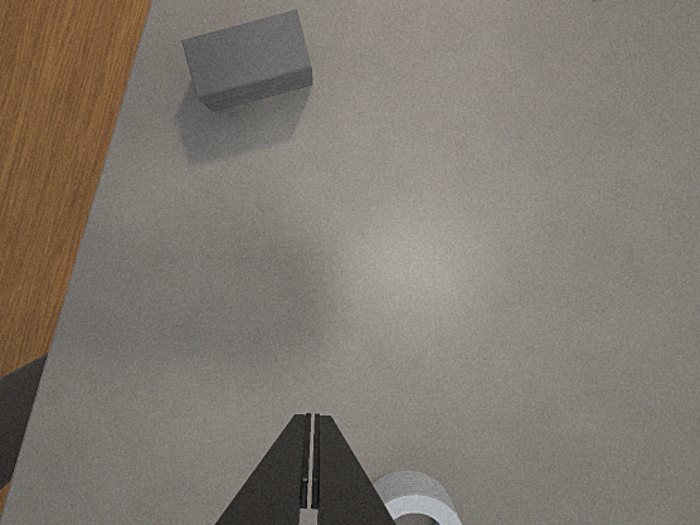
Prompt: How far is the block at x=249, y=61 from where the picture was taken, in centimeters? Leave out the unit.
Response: 17.5

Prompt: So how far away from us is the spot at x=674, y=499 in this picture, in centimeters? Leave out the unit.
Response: 24.8

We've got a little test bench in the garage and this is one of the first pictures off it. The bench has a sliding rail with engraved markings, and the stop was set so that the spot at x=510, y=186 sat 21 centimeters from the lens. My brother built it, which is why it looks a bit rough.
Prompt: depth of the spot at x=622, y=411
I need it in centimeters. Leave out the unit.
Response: 22.9

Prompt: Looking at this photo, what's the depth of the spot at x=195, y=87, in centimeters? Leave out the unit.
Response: 16.7

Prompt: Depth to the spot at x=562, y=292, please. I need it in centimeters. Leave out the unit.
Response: 21.9

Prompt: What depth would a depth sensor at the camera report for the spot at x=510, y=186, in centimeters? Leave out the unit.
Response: 21

